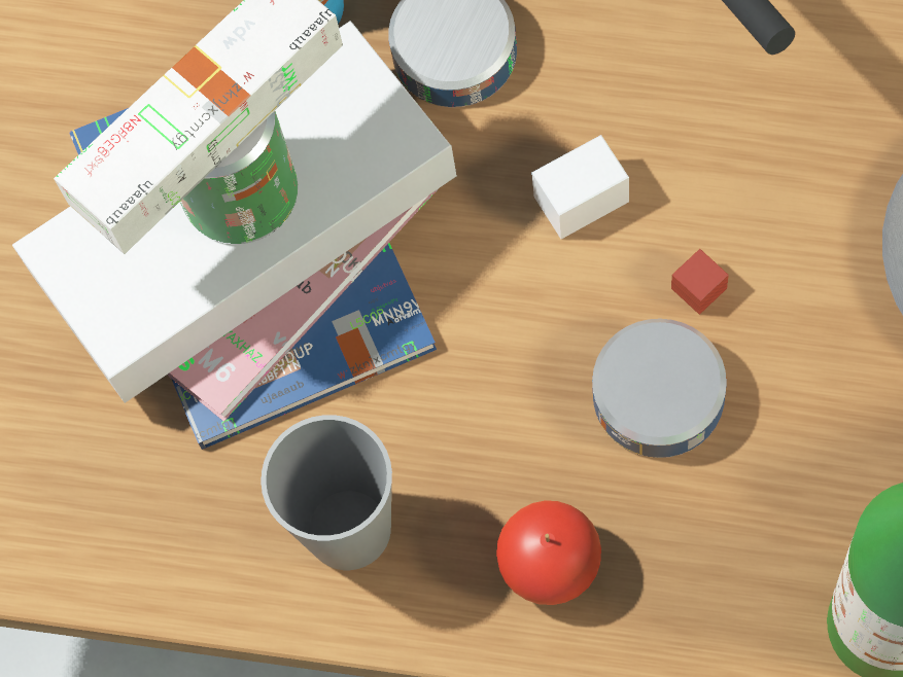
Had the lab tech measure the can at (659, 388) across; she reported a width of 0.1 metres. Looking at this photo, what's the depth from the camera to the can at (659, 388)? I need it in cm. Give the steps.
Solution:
Real size: about 10.0 cm (your figure)
Opposite edges: (593, 388), (725, 388)
Apparent size = 725 - 593 = 132 px
Focal length: about 2330 px
Distance = focal length * real size / apparent size = 2330 * 10.0 / 132 = 176.5 cm
